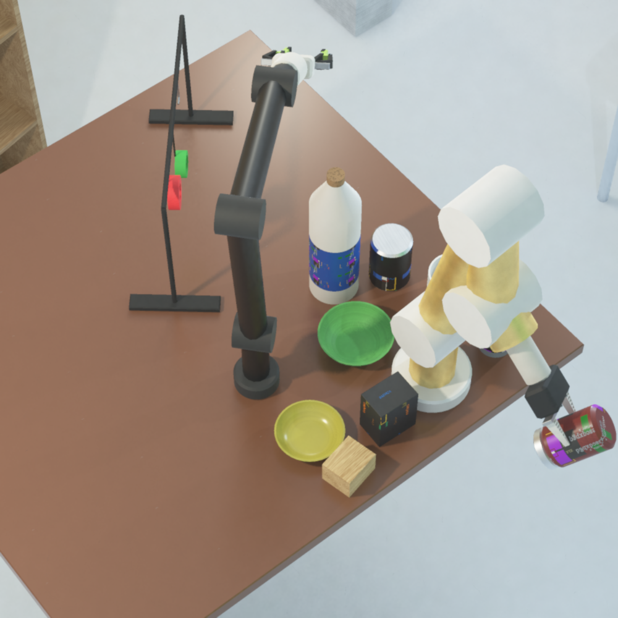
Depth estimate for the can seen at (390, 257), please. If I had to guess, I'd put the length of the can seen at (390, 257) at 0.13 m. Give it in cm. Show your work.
True size: about 12.4 cm
Edge pixels: (389, 291), (392, 224)
Size in the image = sqrt((392 - 389)^2 + (291 - 224)^2) = 67 px
Focal length: about 1680 px
Distance = focal length * true size / size in the image = 1680 * 12.4 / 67 = 310.9 cm
